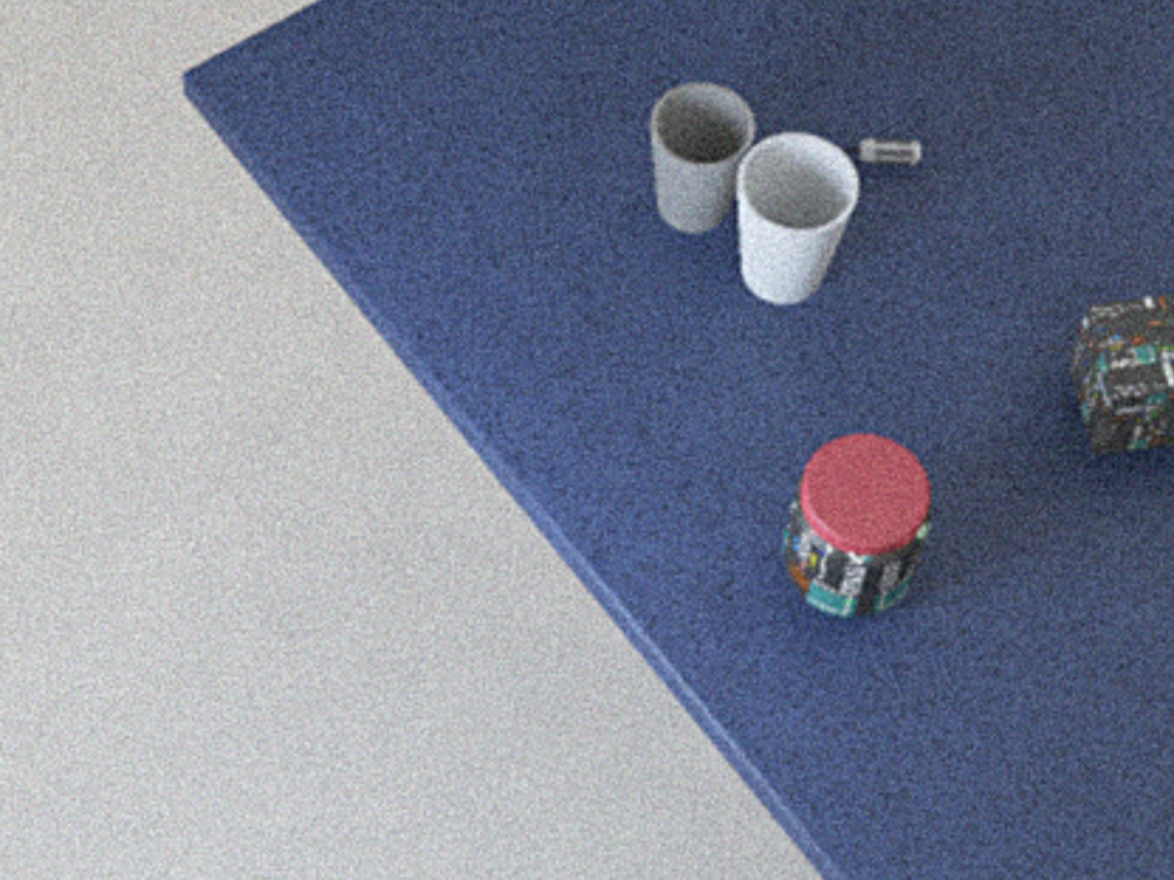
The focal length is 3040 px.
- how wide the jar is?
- The jar: about 0.08 metres.
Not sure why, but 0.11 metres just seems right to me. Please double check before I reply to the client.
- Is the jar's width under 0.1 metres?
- Yes.
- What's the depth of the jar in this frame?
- I'd say 1.85 metres.
